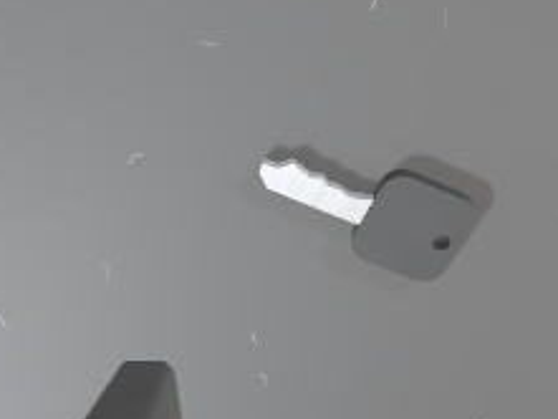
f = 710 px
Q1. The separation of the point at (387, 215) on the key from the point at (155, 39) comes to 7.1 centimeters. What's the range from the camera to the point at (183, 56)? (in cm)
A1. 16.8 cm

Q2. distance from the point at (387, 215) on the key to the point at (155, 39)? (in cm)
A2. 7.1 cm

